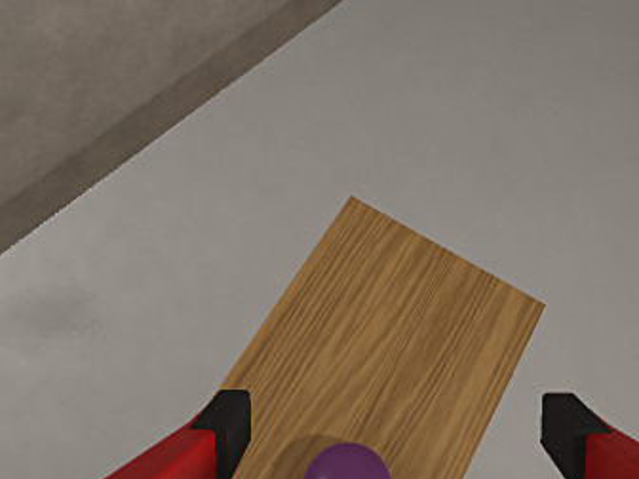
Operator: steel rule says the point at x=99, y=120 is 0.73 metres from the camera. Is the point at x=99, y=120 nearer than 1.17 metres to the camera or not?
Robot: Yes.
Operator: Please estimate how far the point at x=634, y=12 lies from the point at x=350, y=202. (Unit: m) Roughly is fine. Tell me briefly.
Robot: It comes to 0.42 metres.
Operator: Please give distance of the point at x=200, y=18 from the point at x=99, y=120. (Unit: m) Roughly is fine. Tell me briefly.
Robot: It comes to 0.18 metres.
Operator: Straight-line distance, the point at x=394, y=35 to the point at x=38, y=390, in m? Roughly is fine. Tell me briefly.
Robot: Straight line: 0.49 metres.
